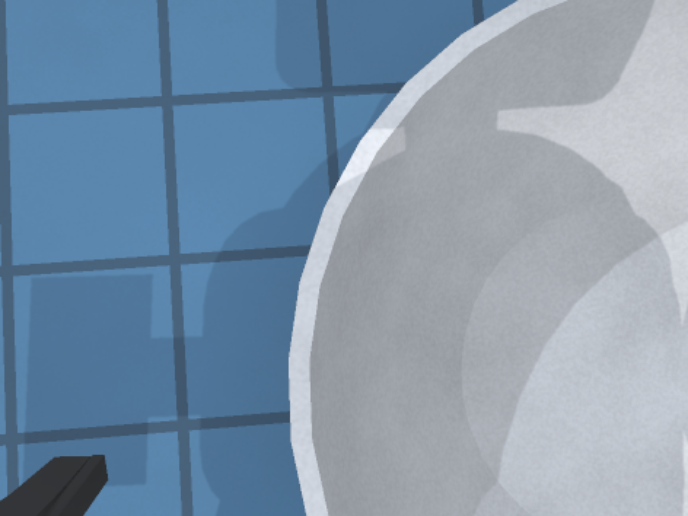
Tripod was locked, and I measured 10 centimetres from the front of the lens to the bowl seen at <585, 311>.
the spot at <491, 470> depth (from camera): 9.7 centimetres.
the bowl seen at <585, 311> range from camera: 10 centimetres.
